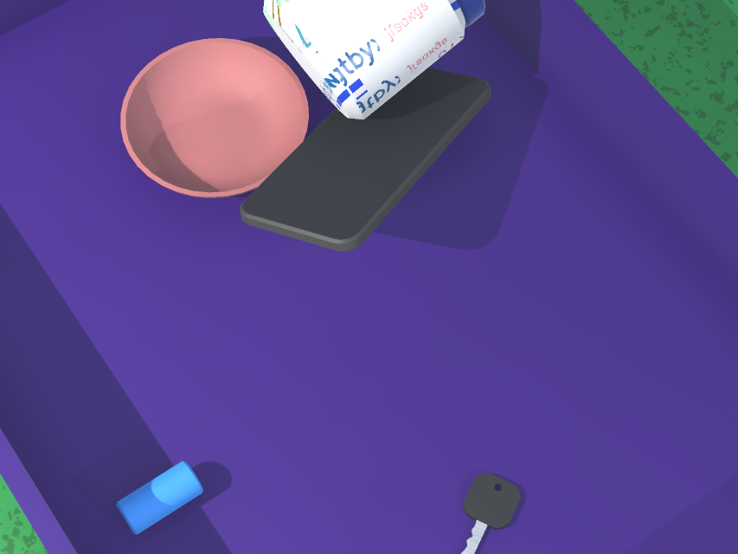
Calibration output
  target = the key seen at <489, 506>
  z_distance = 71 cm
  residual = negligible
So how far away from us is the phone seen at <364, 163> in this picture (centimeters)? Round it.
~75 cm.
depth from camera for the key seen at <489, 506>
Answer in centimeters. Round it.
71 cm.
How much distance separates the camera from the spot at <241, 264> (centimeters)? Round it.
~77 cm.
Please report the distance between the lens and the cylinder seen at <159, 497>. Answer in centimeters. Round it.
~70 cm.
